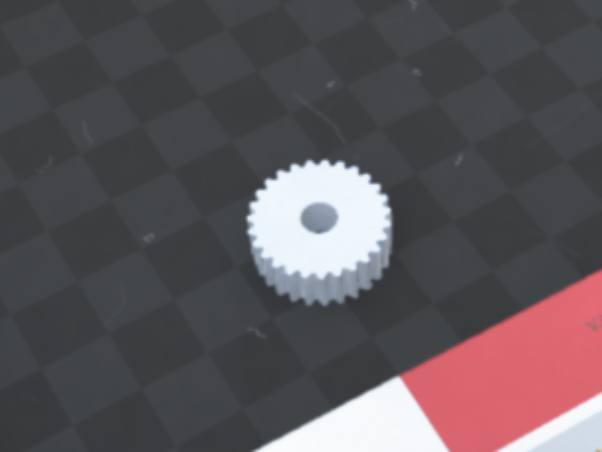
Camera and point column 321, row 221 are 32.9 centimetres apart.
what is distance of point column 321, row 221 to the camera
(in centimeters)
32.9 centimetres.

